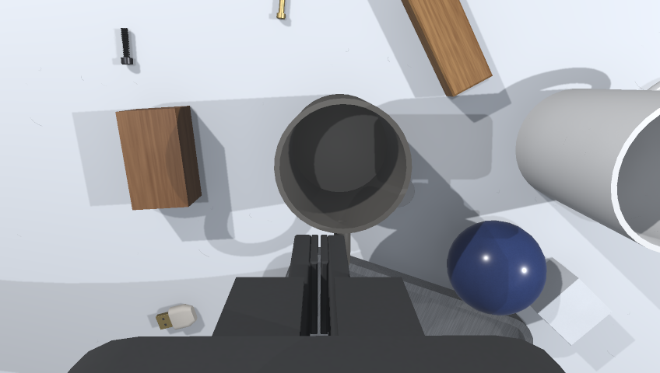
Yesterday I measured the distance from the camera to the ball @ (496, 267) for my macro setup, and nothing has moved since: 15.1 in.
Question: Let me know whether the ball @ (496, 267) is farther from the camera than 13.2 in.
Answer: yes

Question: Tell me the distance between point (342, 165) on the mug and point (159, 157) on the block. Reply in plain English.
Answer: As the crow flies, point (342, 165) on the mug to point (159, 157) on the block is 6.9 in.

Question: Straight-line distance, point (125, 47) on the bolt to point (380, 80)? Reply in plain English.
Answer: From point (125, 47) on the bolt to point (380, 80) it is 9.8 in.

